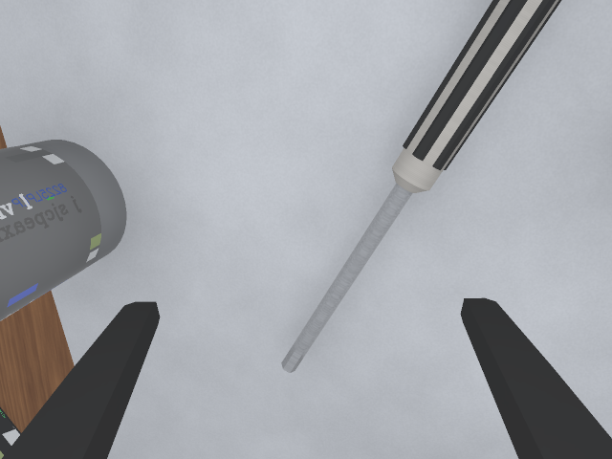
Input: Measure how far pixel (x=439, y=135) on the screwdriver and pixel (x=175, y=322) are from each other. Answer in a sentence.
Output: The 3D distance between pixel (x=439, y=135) on the screwdriver and pixel (x=175, y=322) comes to 124 mm.
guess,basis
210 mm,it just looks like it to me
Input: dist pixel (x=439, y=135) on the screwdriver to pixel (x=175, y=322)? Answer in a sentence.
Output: The Euclidean distance from pixel (x=439, y=135) on the screwdriver to pixel (x=175, y=322) measures 124 mm.
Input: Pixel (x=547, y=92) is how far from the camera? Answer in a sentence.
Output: The camera is separated from pixel (x=547, y=92) by 122 mm.
